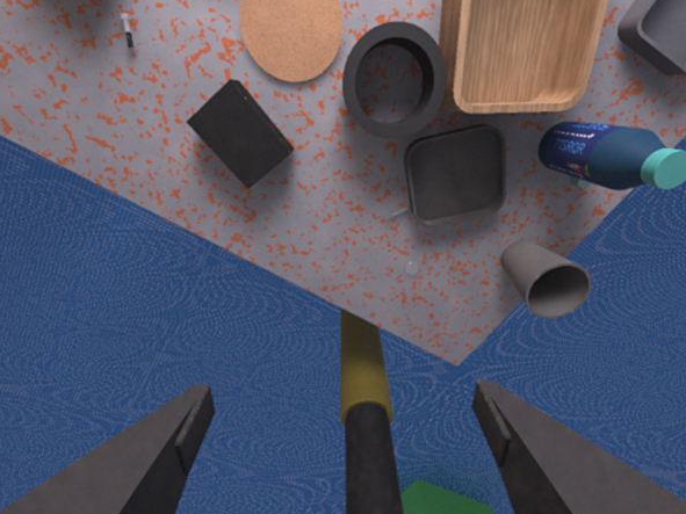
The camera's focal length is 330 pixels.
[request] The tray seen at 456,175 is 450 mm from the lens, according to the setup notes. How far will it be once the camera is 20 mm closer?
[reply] 430 mm
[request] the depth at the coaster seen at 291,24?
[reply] roughly 373 mm
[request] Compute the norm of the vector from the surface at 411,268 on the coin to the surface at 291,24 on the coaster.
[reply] roughly 357 mm
